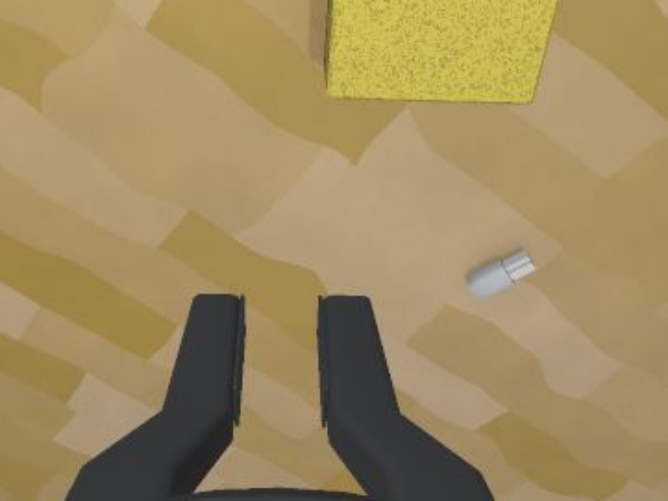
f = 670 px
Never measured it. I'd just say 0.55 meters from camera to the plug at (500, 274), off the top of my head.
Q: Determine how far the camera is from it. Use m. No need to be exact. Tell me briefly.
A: About 0.42 meters from the camera.
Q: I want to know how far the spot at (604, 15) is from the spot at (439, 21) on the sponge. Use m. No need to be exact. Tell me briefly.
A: 0.1 meters
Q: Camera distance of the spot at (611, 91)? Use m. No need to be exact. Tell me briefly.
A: Roughly 0.37 meters from the viewpoint.
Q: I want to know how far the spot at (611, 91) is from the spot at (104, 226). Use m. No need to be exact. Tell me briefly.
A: The distance is about 0.29 meters.
